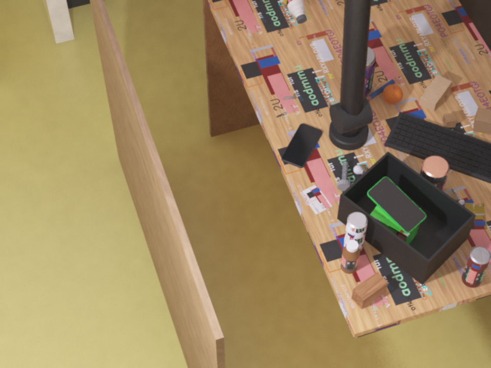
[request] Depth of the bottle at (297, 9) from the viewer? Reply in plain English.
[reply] Relative to the camera, the bottle at (297, 9) sits at a depth of 2.98 metres.
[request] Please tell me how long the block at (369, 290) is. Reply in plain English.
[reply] The span of the block at (369, 290) along its longest direction is 0.1 metres.
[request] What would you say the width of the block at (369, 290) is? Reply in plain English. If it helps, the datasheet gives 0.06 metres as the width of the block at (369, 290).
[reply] In reality, the block at (369, 290) is 0.06 metres wide.
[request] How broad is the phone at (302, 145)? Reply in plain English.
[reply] The width of the phone at (302, 145) is 0.08 metres.
